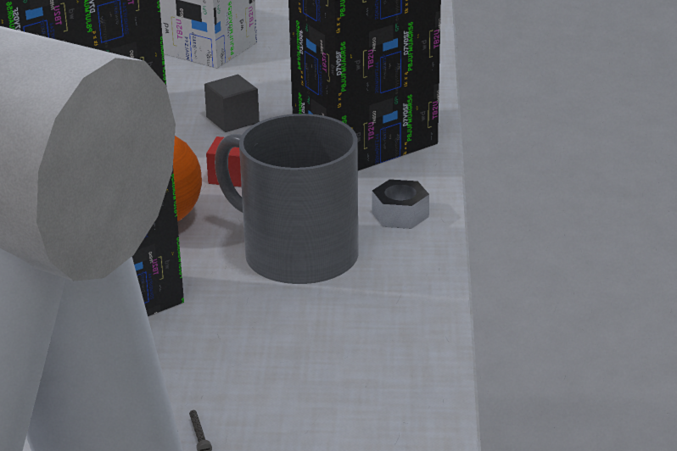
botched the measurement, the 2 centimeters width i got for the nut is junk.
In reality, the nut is 4 centimeters wide.
